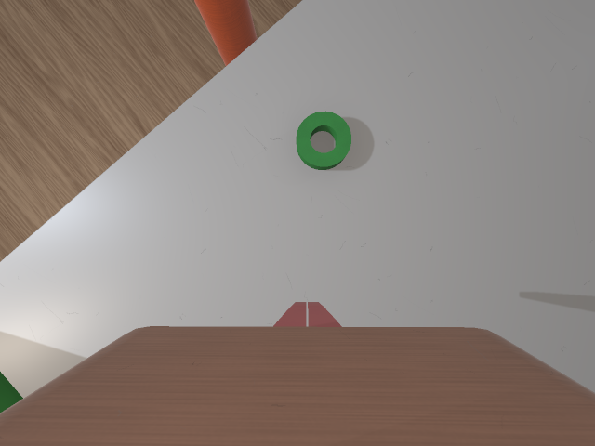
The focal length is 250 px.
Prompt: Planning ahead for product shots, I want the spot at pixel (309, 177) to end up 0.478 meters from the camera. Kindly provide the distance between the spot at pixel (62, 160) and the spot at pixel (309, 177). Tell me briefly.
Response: Just about 1.328 meters.

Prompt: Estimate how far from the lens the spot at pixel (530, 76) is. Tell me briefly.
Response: 0.302 meters or so.

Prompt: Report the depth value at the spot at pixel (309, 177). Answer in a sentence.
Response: The depth is 0.306 meters.

